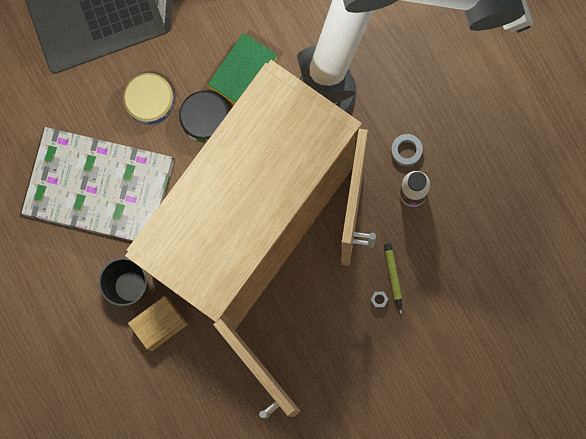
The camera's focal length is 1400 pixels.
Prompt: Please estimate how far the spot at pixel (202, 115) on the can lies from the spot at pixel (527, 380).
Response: Approximately 0.7 meters

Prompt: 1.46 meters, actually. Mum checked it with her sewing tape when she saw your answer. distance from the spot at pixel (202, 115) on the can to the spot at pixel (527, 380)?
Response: 1.46 meters

